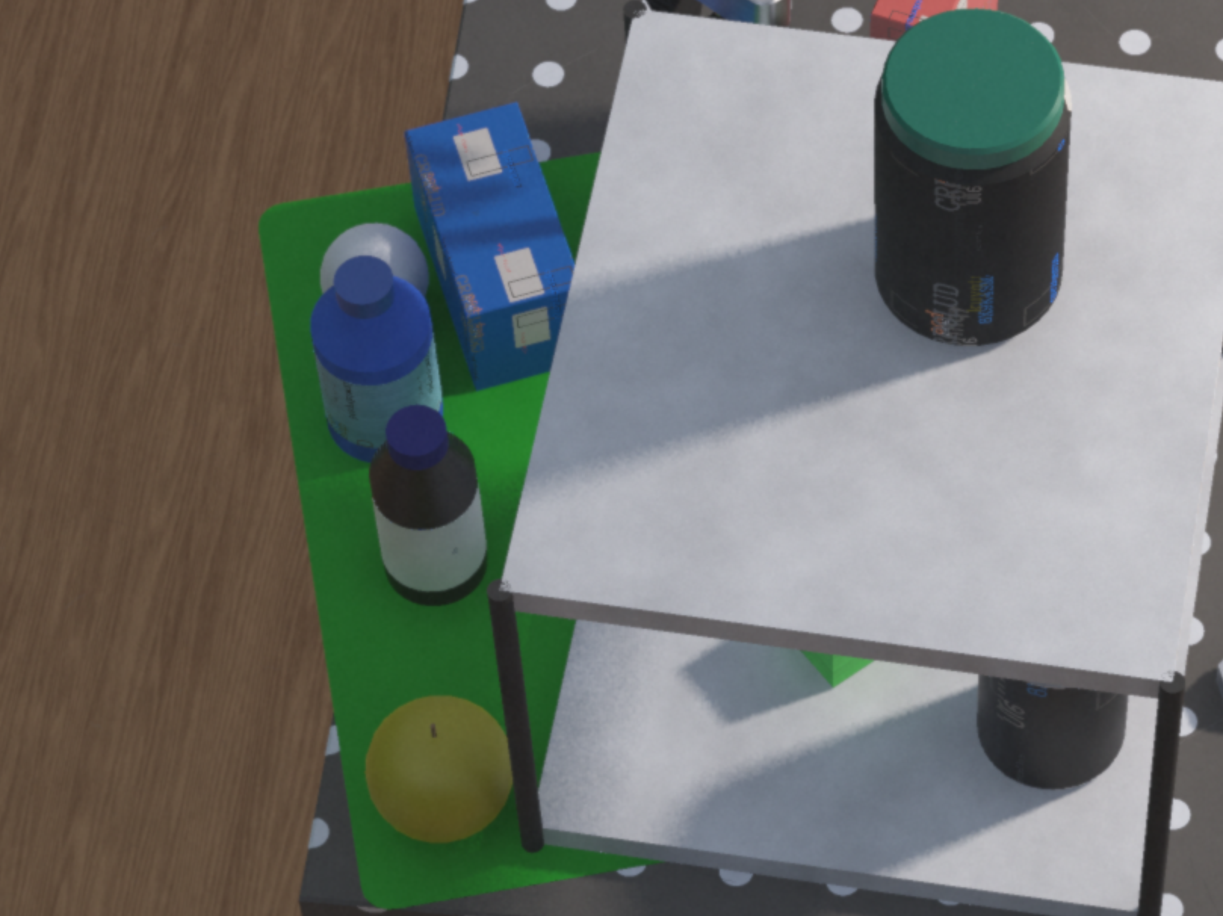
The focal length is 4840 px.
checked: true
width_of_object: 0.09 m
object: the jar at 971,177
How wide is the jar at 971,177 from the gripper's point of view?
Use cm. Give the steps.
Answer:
Real span = 9.0 cm (as stated)
So the width is 9.0 cm.
